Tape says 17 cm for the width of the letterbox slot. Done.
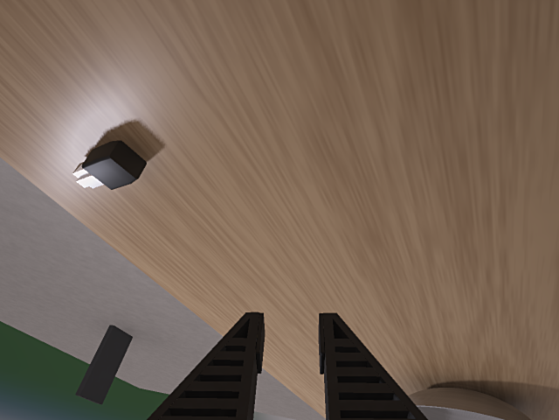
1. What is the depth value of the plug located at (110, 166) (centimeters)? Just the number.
19
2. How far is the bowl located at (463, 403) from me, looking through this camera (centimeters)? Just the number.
32.2
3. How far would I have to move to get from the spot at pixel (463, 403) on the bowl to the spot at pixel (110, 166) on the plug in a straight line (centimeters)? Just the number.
30.1
